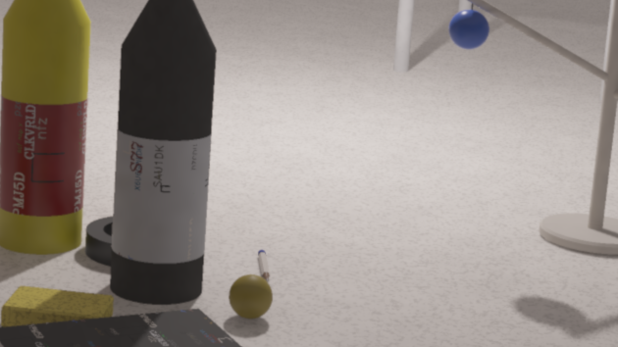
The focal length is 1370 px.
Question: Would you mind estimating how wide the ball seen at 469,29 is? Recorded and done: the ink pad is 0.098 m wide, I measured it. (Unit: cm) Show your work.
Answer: Distance ≈ 144.9 cm
Edge pixels: (451, 35), (488, 23)
Size in pixels = √((488 - 451)² + (35 - 23)²) = 39 px
Actual size = distance · size in pixels / focal length = 144.9 · 39 / 1370 = 4.1 cm
